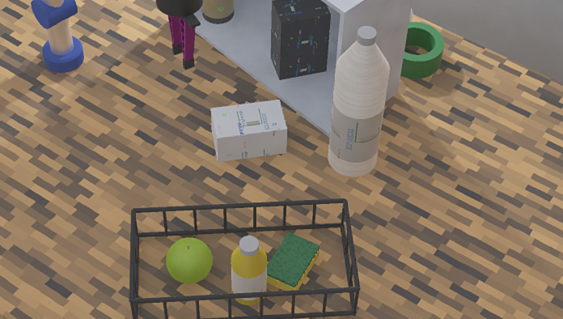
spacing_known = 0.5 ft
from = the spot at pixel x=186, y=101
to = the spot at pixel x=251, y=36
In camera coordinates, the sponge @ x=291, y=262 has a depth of 4.1 ft.
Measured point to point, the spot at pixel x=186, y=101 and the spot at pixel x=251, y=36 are 0.5 ft apart.
